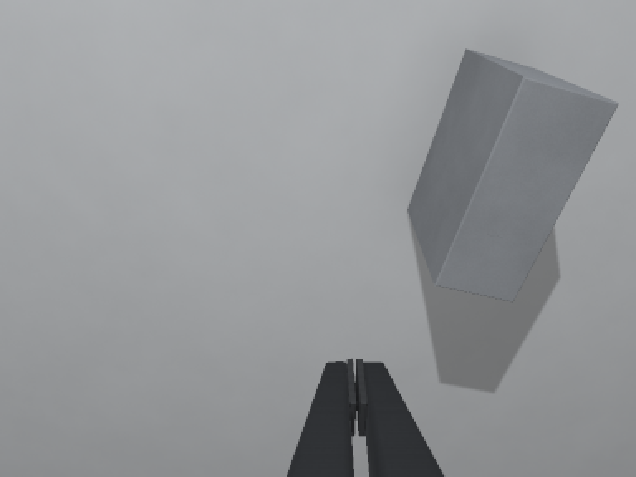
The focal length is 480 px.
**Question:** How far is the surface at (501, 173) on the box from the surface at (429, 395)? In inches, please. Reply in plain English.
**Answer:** Taking depth into account, the surface at (501, 173) on the box and the surface at (429, 395) are 9.8 in apart.

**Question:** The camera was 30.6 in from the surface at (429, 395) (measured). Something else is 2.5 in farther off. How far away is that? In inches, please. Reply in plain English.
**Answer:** That comes to 33.1 in.

